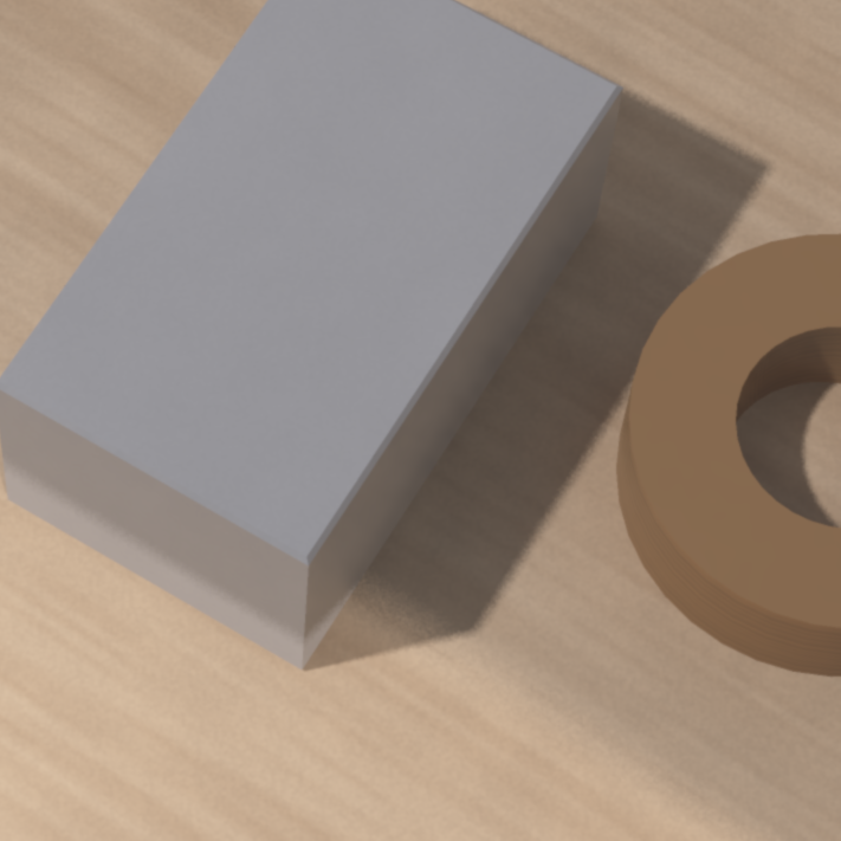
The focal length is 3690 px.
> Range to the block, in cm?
51.7 cm.
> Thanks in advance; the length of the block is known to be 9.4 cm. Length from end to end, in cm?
9.4 cm.
